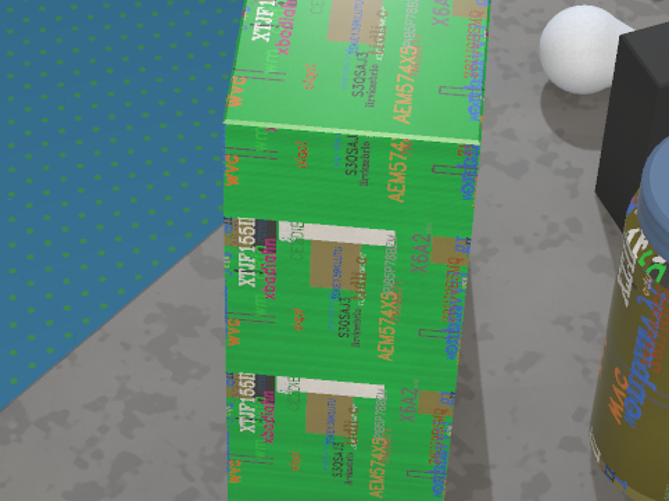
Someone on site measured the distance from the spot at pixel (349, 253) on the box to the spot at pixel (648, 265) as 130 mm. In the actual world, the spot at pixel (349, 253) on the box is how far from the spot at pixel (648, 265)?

130 mm

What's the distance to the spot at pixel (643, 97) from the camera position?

936 mm

